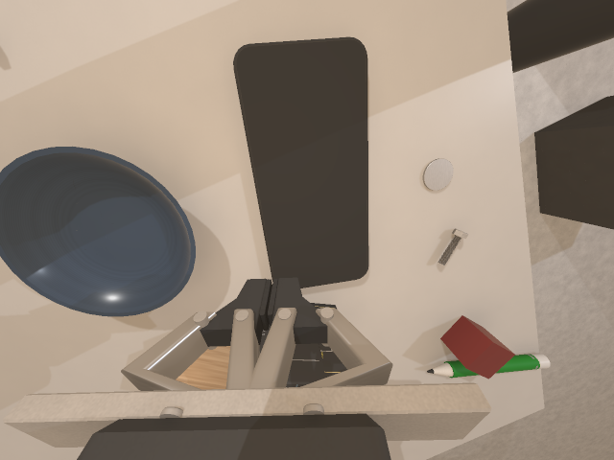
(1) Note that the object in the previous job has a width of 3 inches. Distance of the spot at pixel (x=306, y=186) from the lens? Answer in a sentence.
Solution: Seen from the camera, the spot at pixel (x=306, y=186) lies at a depth of 6 inches.
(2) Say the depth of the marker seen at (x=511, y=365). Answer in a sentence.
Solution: The camera is separated from the marker seen at (x=511, y=365) by 9 inches.
